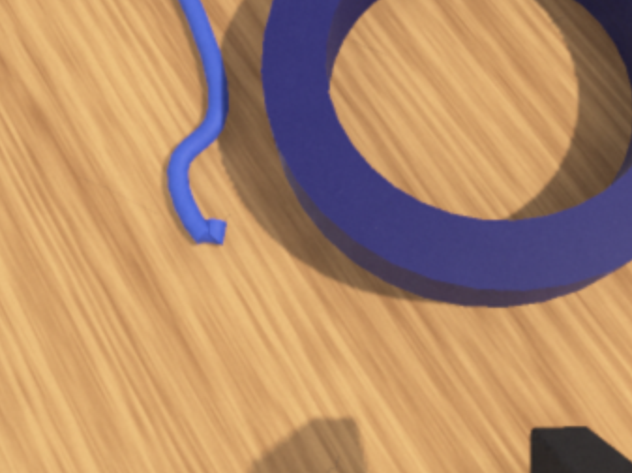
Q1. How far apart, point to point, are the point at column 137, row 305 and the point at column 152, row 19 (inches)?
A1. 3 inches.

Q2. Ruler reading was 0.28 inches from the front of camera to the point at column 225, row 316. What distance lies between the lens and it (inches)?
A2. It looks closer to 7.7 inches, so I'd double-check that 0.28 inches.

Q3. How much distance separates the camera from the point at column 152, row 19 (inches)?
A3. 8.4 inches.

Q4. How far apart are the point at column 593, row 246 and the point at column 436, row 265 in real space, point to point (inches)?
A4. 1.3 inches.

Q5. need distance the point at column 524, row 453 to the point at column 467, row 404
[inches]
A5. 0.6 inches.

